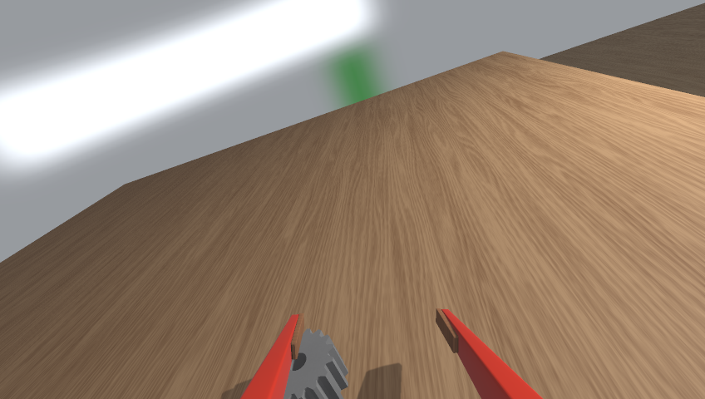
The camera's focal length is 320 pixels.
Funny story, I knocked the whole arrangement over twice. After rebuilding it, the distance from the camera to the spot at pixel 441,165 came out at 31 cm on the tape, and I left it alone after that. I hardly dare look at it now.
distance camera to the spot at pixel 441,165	31 cm
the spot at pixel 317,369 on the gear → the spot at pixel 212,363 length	8.8 cm
